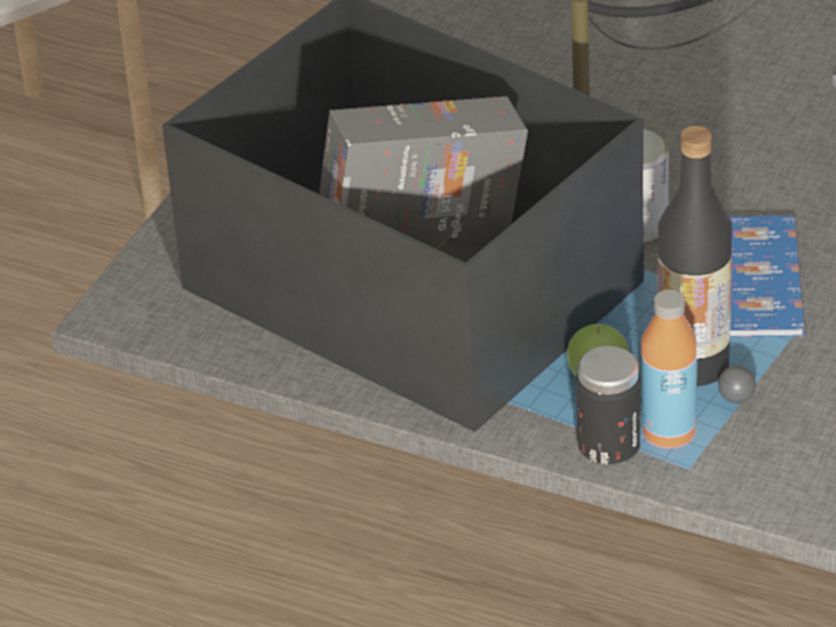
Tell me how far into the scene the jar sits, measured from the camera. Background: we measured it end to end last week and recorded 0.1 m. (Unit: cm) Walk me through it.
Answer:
Physical span ≈ 10.0 cm (from the question)
Edges: (608, 346), (608, 463)
Span in pixels = 463 - 346 = 117 px
Focal length ≈ 3290 px
Distance = focal length · physical span / span in pixels = 3290 · 10.0 / 117 = 281.2 cm
